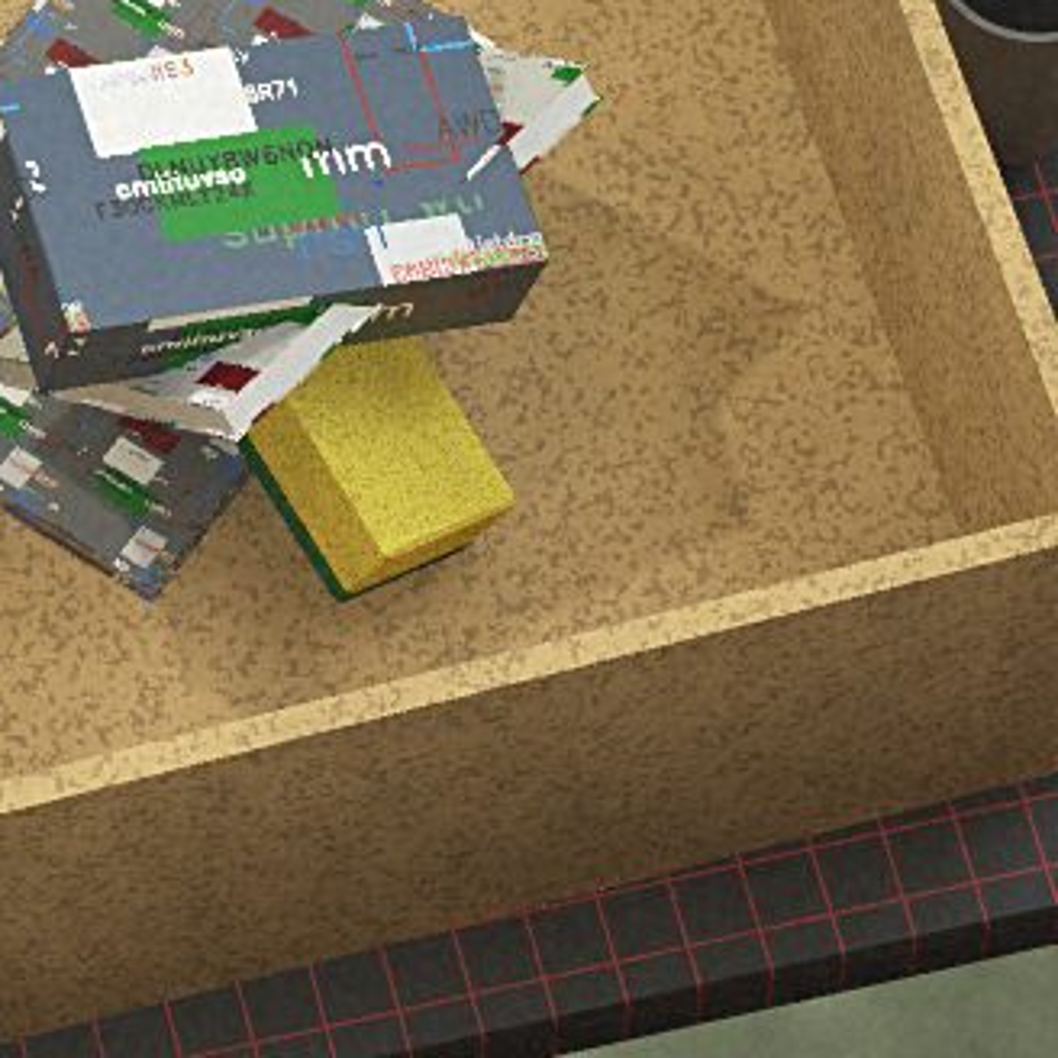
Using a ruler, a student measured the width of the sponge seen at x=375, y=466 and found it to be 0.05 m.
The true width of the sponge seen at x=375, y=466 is 0.05 m.
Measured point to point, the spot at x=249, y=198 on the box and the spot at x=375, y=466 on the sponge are 0.08 m apart.
